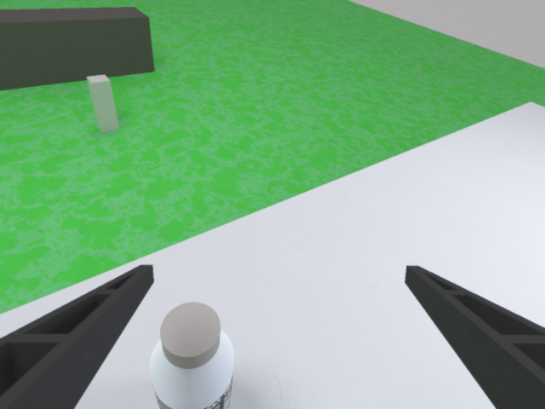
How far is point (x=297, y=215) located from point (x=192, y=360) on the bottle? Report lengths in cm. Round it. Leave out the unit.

27

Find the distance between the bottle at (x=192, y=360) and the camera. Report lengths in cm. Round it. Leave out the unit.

17

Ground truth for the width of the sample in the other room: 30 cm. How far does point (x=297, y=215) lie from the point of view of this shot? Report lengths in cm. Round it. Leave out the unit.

42

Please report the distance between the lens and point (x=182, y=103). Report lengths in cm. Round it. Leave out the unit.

198

